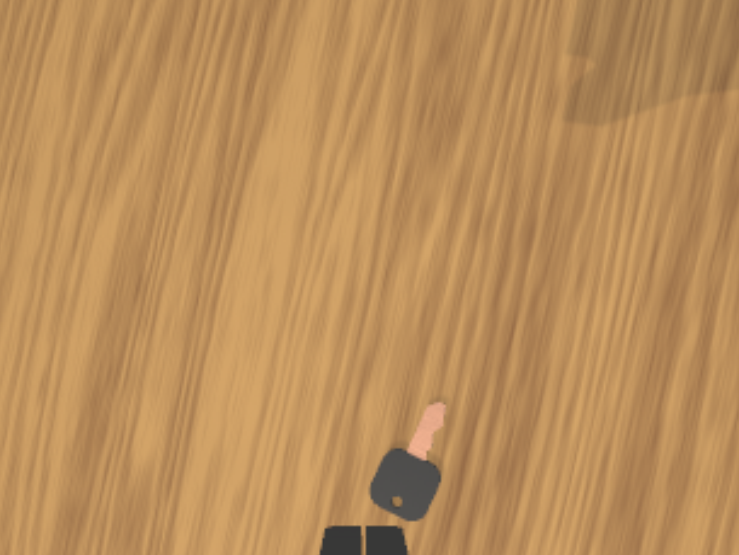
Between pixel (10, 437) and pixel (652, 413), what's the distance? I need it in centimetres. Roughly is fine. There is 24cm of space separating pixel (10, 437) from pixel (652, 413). 24cm
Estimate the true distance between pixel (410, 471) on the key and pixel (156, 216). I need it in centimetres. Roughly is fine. ~14cm
